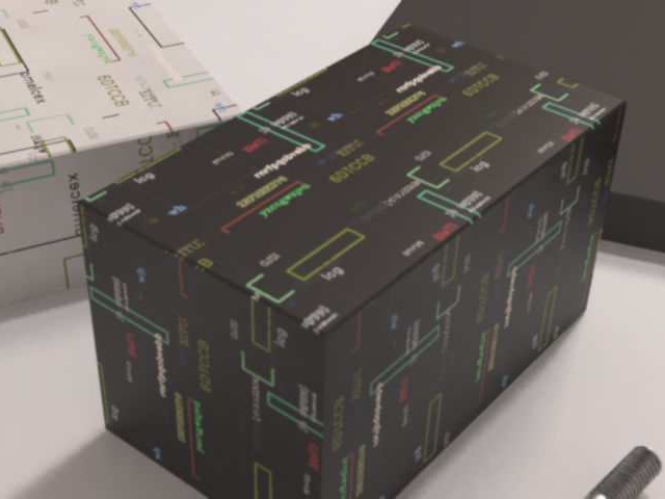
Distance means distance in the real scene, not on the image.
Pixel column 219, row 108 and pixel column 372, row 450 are 14 centimetres apart.
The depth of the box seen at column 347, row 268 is 27 centimetres.
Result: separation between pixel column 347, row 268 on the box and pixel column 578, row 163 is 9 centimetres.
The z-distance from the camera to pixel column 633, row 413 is 34 centimetres.
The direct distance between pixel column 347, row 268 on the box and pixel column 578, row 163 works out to 9 centimetres.
